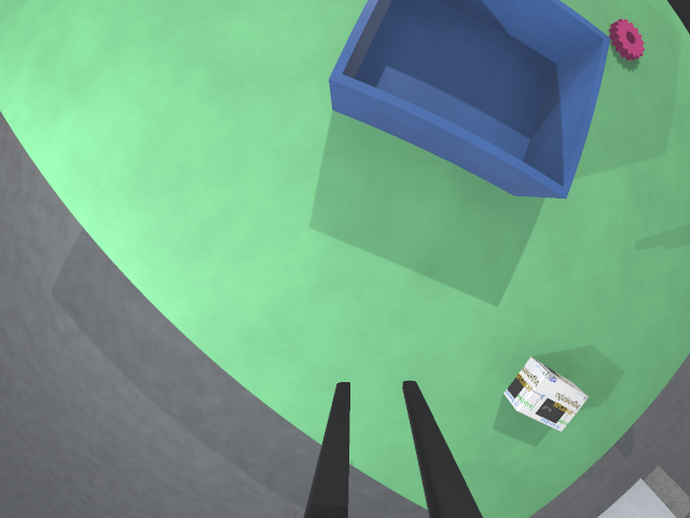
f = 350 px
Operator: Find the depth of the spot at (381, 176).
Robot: 241 millimetres.
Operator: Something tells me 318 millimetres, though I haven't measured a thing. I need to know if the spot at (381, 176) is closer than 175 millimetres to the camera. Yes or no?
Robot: No.
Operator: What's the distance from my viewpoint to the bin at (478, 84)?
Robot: 225 millimetres.
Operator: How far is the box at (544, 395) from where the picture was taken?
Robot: 242 millimetres.
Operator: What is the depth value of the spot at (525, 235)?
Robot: 249 millimetres.
